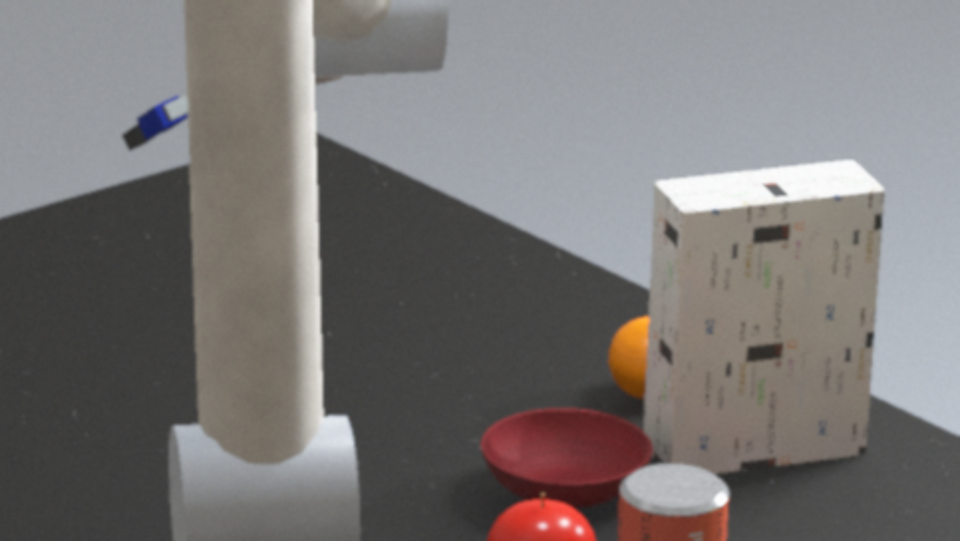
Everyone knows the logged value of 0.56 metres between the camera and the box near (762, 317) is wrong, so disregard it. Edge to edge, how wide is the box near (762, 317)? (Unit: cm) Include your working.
Distance ≈ 289.6 cm
Edge pixels: (651, 311), (873, 321)
Size in the image = √((873 - 651)² + (321 - 311)²) = 222 px
Focal length ≈ 3880 px
True size = distance × size in the image / focal length = 289.6 × 222 / 3880 = 16.6 cm
